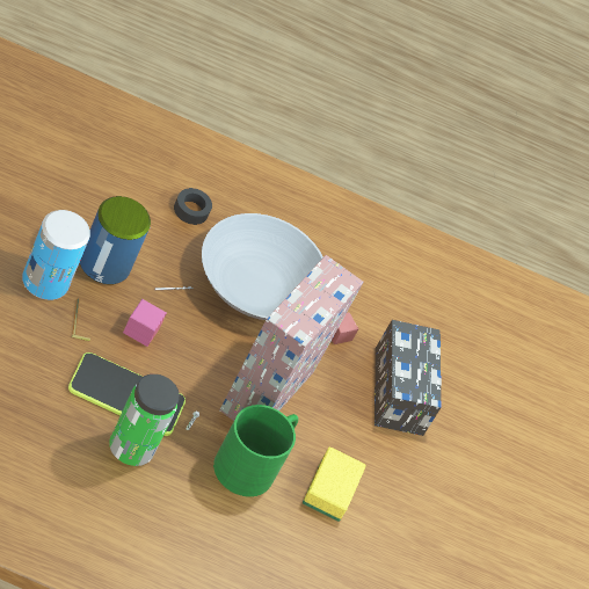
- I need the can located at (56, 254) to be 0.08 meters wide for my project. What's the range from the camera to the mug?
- About 3.61 meters
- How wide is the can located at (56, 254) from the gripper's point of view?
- About 0.06 meters
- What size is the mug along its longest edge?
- About 0.12 meters
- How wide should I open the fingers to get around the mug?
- About 0.08 meters
